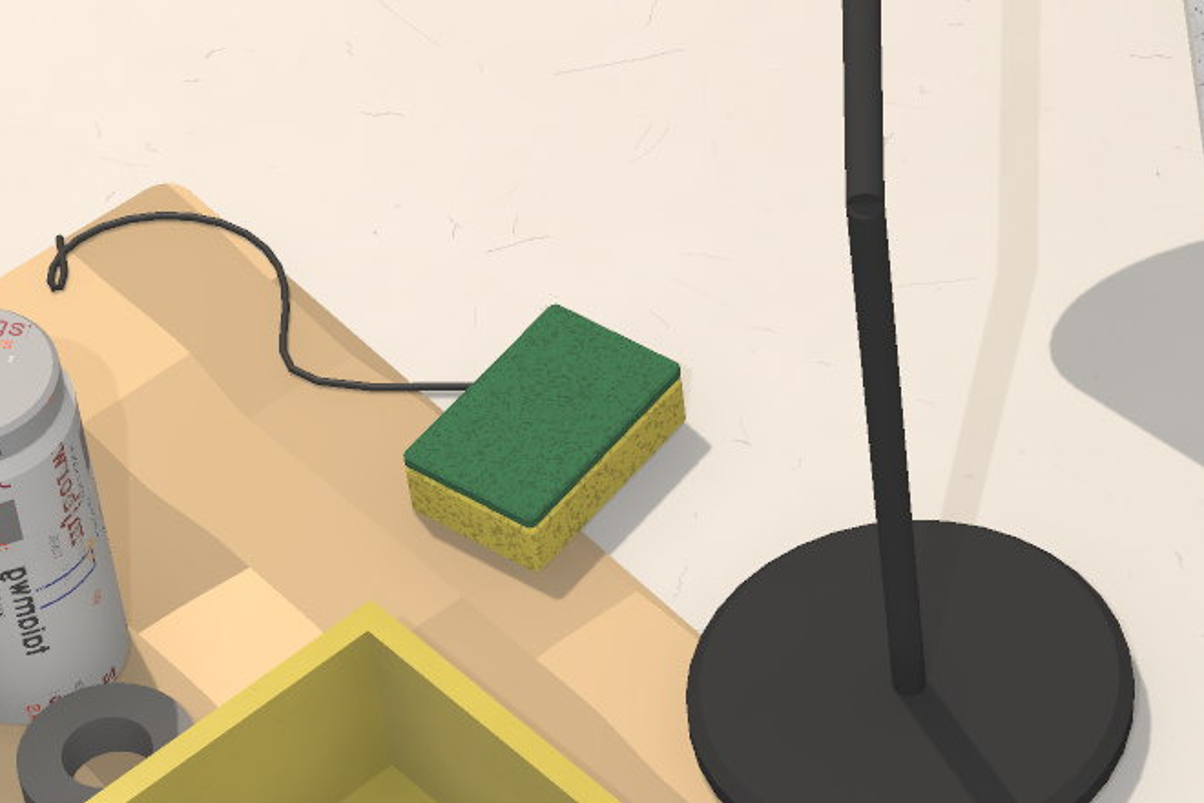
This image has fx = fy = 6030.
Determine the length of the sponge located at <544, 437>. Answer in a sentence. The span of the sponge located at <544, 437> along its longest direction is 0.1 m.
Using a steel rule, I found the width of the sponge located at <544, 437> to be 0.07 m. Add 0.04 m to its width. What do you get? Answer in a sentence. That would be 0.11 m.
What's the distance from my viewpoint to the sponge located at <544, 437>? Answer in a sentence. The camera sees the sponge located at <544, 437> at a depth of 2.31 m.
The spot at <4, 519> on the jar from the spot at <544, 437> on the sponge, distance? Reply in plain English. Straight-line distance, the spot at <4, 519> on the jar to the spot at <544, 437> on the sponge: 0.23 m.
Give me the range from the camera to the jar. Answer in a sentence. The z-distance from the camera to the jar is 2.18 m.
